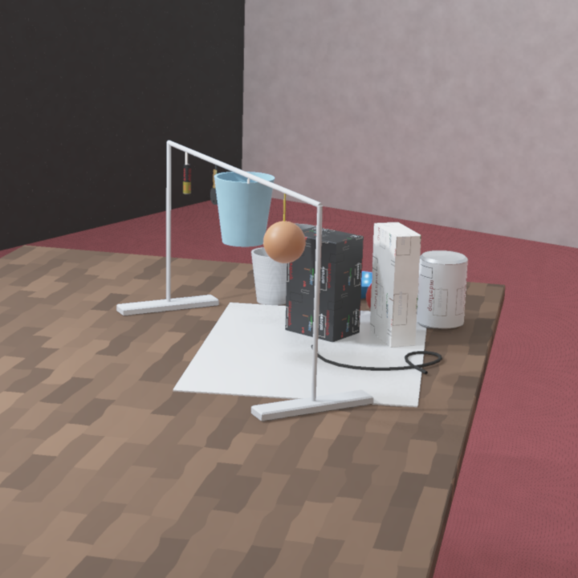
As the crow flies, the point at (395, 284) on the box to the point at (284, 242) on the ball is 0.28 meters.
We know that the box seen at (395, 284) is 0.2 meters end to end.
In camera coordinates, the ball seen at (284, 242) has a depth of 1.85 meters.
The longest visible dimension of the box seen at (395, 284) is 0.2 meters.
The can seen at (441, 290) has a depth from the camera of 2.22 meters.
